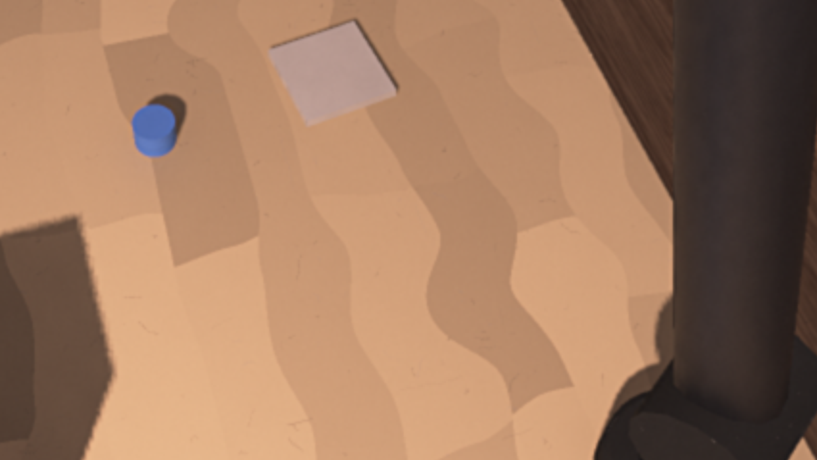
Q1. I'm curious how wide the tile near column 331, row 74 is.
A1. roughly 6.9 centimeters

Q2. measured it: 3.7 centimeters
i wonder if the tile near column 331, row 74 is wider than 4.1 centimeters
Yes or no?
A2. no

